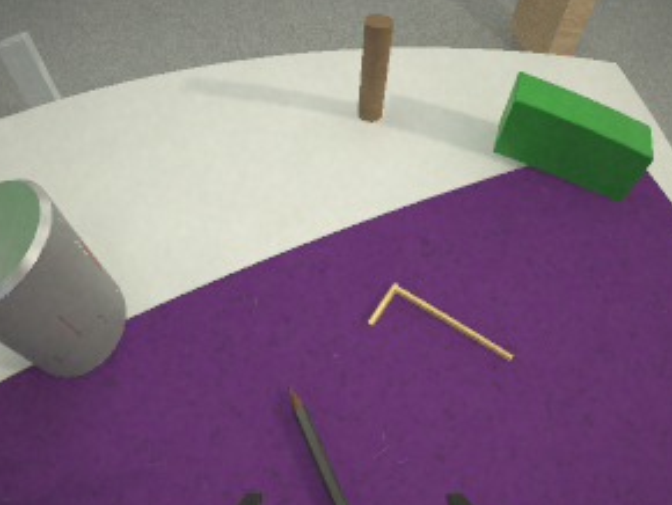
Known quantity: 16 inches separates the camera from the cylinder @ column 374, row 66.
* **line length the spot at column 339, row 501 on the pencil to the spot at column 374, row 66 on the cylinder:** 13.6 inches
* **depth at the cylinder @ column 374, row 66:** 16 inches
